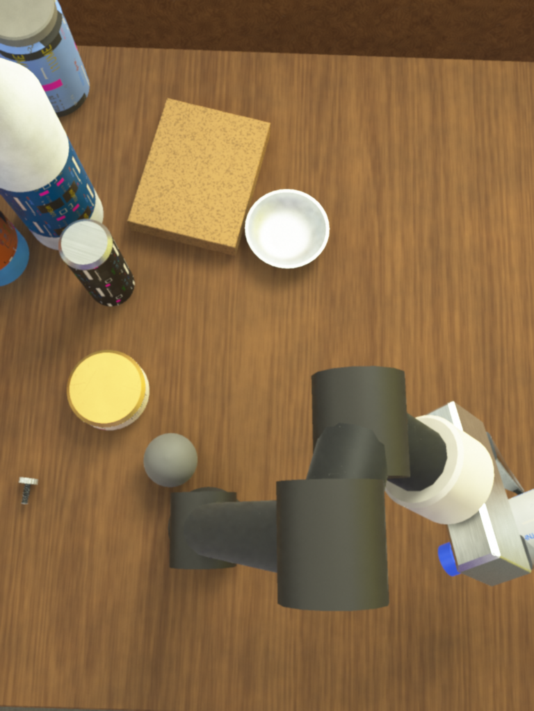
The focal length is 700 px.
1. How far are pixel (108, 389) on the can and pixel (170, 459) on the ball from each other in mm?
about 107 mm
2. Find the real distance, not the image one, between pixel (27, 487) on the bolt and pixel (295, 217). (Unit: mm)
about 430 mm
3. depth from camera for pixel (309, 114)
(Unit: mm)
about 859 mm
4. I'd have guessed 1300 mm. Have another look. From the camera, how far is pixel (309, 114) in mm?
about 859 mm
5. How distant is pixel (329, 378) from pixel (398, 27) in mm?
about 1000 mm
